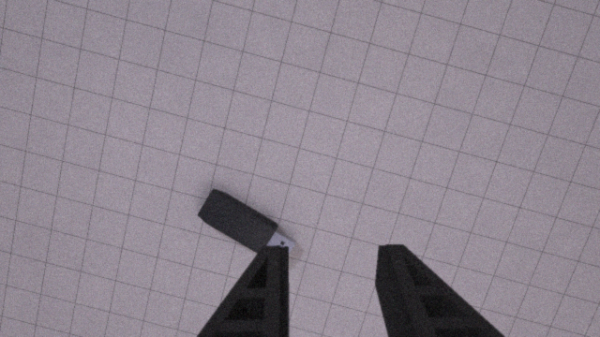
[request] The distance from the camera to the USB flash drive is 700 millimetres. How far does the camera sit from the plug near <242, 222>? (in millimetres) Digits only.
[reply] 229
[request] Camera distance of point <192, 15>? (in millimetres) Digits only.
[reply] 216
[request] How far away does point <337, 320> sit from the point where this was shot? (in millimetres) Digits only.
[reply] 245
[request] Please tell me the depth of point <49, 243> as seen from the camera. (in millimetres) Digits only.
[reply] 242
